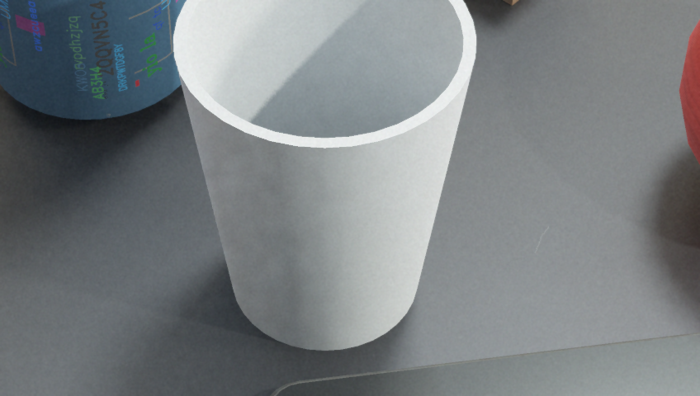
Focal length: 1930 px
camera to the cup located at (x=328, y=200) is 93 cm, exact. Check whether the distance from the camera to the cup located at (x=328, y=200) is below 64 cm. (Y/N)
N
